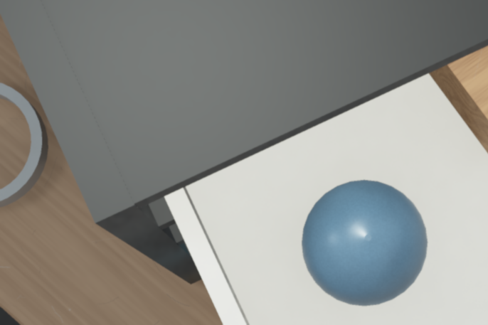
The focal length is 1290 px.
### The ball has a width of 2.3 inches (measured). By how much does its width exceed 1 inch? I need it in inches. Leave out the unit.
1.3

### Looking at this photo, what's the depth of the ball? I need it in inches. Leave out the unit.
22.8

